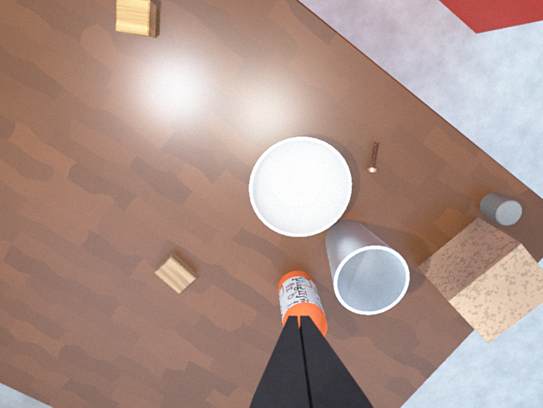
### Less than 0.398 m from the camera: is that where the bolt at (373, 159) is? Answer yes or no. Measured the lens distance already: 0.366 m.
yes

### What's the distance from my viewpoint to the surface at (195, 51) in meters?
0.337 m

